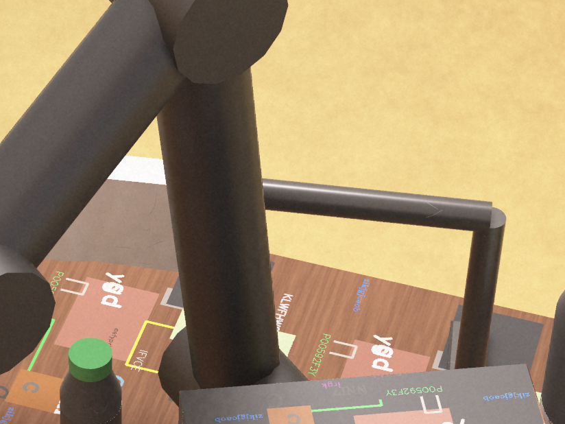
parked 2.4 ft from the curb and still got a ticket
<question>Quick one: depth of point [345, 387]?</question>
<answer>4.9 ft</answer>
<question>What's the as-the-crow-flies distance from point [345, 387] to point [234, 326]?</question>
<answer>0.5 ft</answer>
